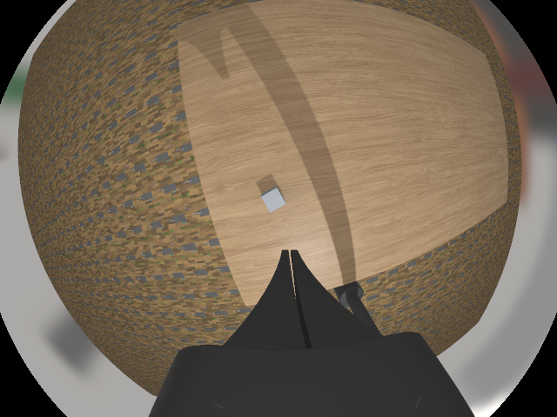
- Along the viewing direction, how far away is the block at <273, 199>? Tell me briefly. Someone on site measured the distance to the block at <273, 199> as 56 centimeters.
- 56 centimeters, as you mentioned.
